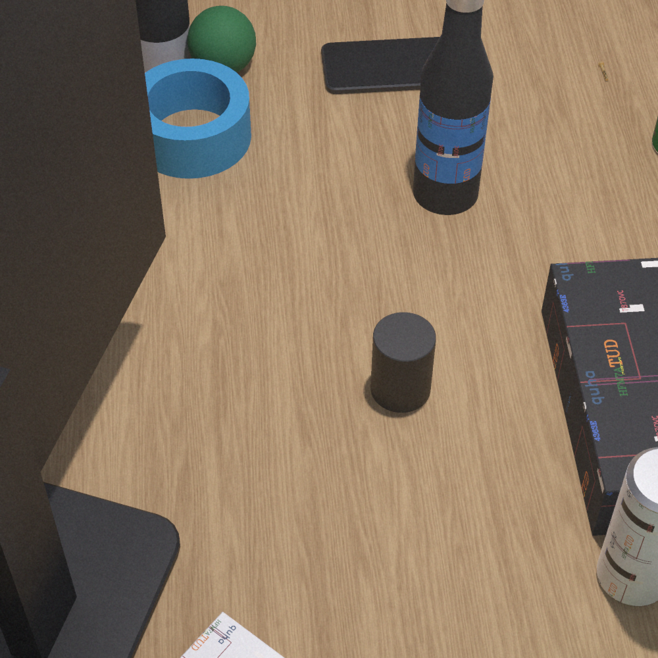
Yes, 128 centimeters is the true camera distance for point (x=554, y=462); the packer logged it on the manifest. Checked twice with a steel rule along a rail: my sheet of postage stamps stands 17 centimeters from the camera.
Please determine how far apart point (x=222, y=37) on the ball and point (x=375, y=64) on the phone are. Straight line: 18.6 centimeters.
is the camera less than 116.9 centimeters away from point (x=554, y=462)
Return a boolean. False
